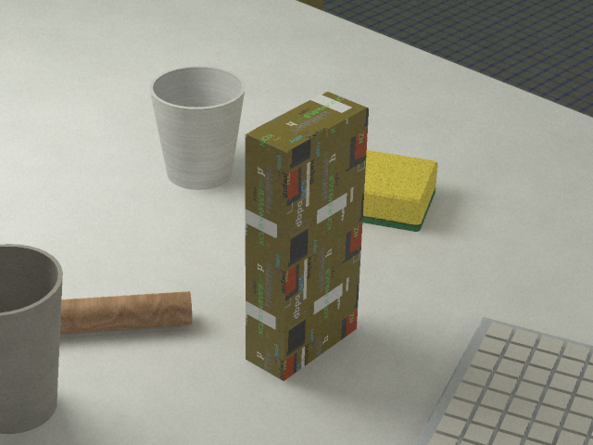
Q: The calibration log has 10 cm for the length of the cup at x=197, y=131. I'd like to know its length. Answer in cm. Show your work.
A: True size ≈ 10.0 cm (from the question)
No estimate is needed, so the answer is 10.0 cm.
